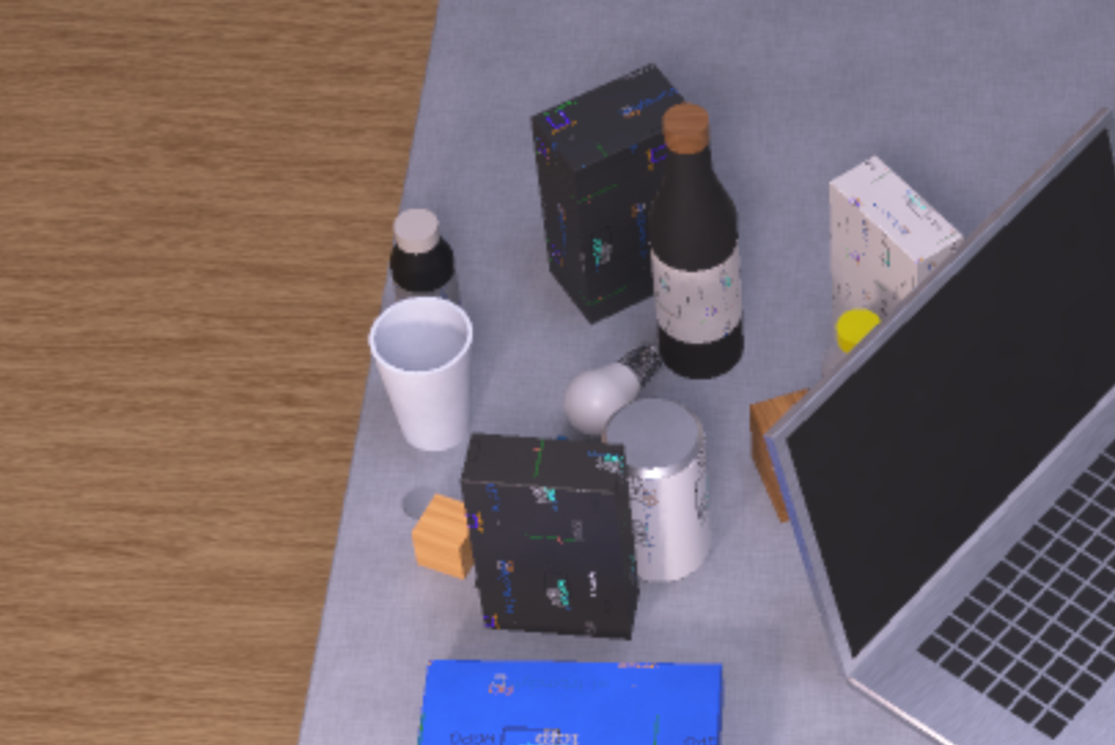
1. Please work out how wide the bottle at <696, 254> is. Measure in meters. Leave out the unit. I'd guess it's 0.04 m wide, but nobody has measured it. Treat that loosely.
0.06
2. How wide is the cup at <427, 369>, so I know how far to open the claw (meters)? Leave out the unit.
0.06
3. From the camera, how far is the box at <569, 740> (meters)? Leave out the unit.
1.97
